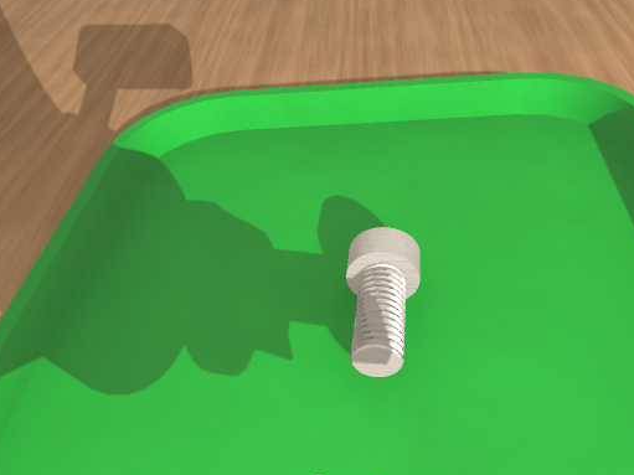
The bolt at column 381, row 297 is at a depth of 19 centimeters.
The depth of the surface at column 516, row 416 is 17 centimeters.
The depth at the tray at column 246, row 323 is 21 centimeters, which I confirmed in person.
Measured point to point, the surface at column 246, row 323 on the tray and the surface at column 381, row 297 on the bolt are 5 centimeters apart.
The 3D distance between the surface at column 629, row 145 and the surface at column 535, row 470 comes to 16 centimeters.
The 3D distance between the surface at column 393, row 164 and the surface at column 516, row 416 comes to 13 centimeters.
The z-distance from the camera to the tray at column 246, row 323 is 21 centimeters.
